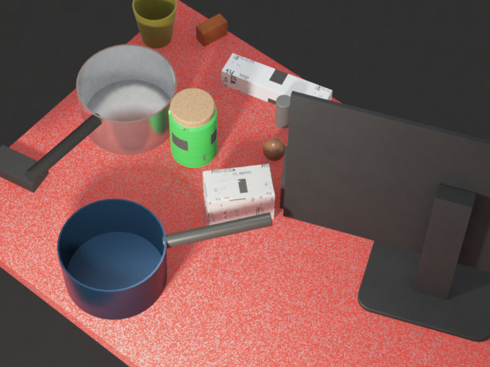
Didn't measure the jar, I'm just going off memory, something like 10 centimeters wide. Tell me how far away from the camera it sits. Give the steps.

Actual size ~ 7.8 cm
Endpoints: (169, 127), (217, 127)
Size in the image = 217 - 169 = 48 px
Focal length ~ 1320 px
Distance = focal length * actual size / size in the image = 1320 * 7.8 / 48 = 214.5 cm
